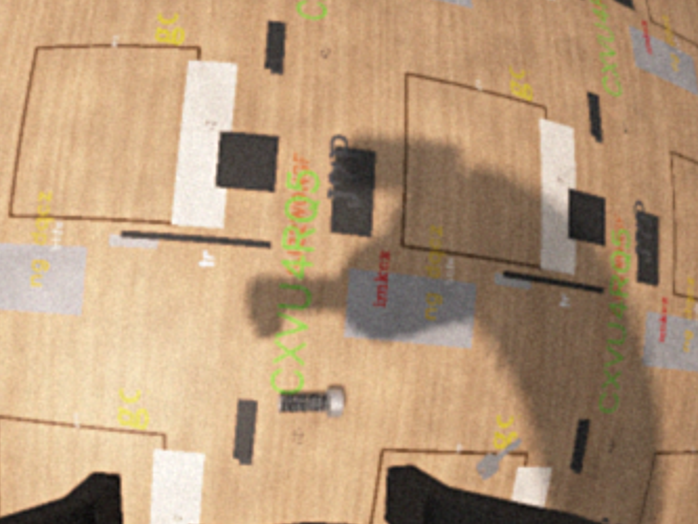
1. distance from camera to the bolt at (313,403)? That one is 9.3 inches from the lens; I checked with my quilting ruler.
9.3 inches from the camera.
